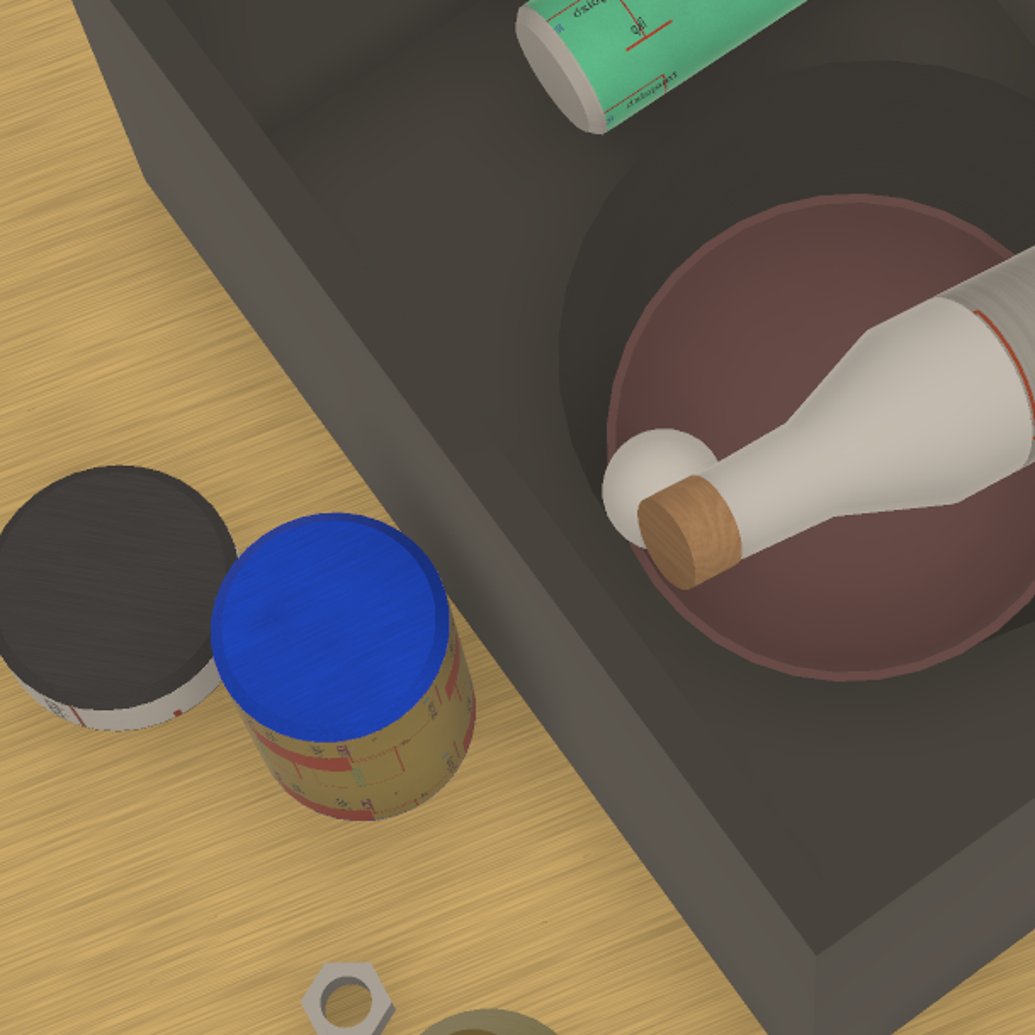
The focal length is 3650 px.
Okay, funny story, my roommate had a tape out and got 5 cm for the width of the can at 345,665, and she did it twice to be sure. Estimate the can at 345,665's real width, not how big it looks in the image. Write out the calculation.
Actual size ~ 5.0 cm (as stated)
So the width is 5.0 cm.
